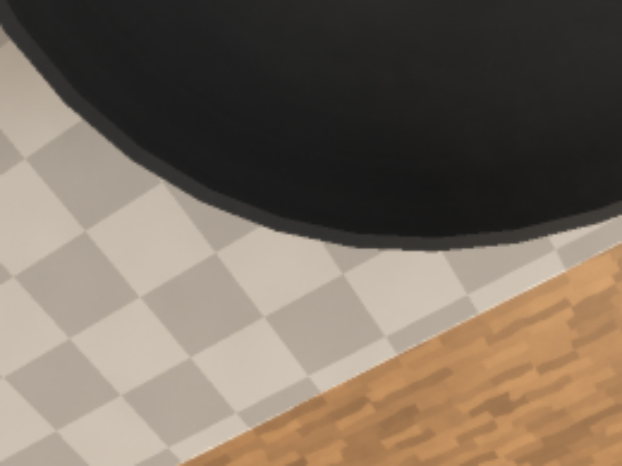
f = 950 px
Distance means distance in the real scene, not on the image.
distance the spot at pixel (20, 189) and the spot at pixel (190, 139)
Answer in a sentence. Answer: The straight-line distance between the spot at pixel (20, 189) and the spot at pixel (190, 139) is 0.067 metres.
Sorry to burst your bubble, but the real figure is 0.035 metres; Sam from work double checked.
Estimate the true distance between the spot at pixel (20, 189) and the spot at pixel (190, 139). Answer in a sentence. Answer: The vector from the spot at pixel (20, 189) to the spot at pixel (190, 139) has a length of 0.035 metres.
